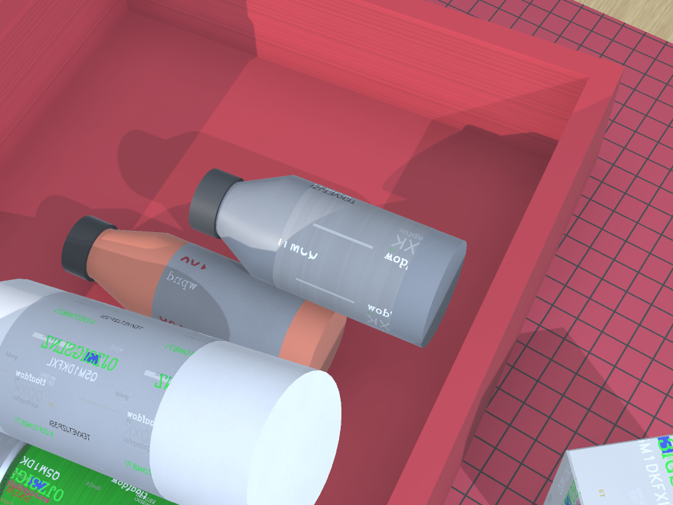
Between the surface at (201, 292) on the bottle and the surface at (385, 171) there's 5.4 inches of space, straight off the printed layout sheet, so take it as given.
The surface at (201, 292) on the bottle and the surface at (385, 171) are 5.4 inches apart.
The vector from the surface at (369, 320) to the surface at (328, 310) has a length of 1.1 inches.
